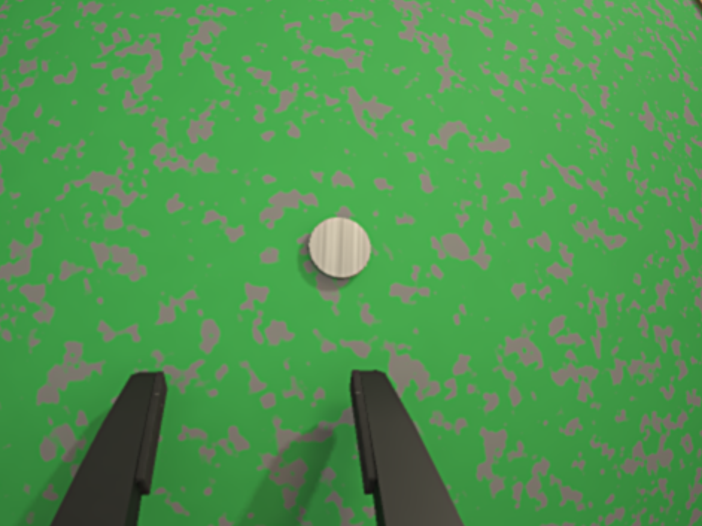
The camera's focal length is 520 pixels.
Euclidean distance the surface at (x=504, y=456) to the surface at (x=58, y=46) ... 20.6 centimetres.
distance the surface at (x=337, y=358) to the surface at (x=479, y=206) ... 7.1 centimetres.
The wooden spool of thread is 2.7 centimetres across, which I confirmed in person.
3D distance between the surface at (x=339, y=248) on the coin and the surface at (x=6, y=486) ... 12.2 centimetres.
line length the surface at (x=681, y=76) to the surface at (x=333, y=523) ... 26.3 centimetres.
